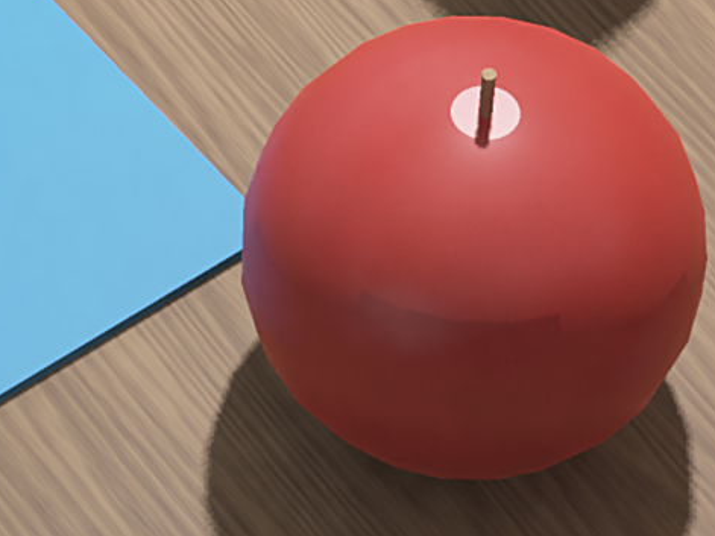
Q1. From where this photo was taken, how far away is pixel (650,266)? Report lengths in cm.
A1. roughly 89.1 centimeters

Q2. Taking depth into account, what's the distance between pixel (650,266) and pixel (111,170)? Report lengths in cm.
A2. roughly 12.5 centimeters

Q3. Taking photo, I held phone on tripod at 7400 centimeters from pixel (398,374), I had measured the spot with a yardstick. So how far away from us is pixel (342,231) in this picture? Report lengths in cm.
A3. roughly 88.6 centimeters

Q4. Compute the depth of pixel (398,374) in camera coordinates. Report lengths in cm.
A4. I think there's been a mix-up: it looks like 88.7 centimeters, not 7400 centimeters.

